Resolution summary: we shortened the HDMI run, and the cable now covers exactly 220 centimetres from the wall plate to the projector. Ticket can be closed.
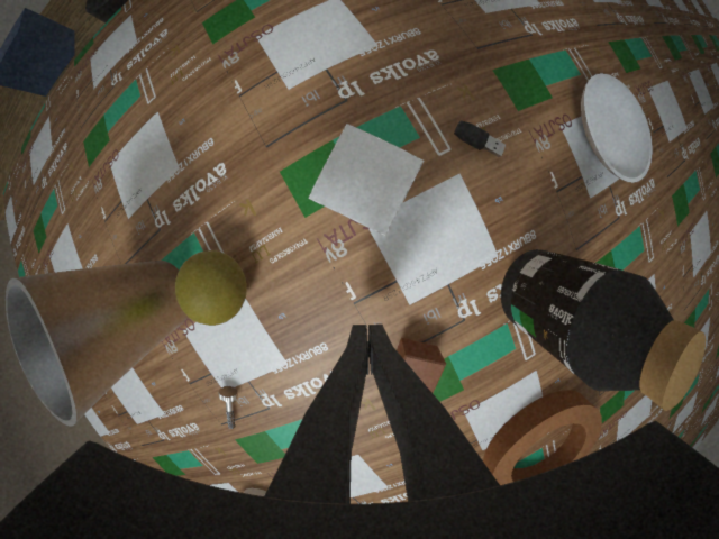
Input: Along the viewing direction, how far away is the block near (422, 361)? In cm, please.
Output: ~14.6 cm.
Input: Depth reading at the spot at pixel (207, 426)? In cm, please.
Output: ~19.3 cm.
